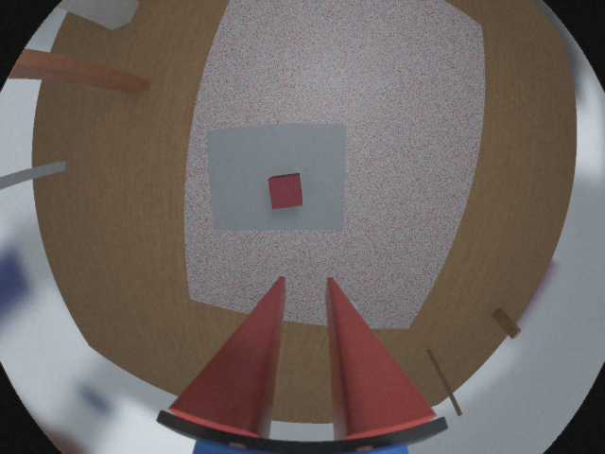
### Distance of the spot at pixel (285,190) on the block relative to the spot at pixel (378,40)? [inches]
17.9 in.

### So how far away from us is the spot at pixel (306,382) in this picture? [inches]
83 in.

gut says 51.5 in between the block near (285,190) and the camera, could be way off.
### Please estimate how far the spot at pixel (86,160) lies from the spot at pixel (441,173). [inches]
106.2 in.

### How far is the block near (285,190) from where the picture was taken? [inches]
16 in.

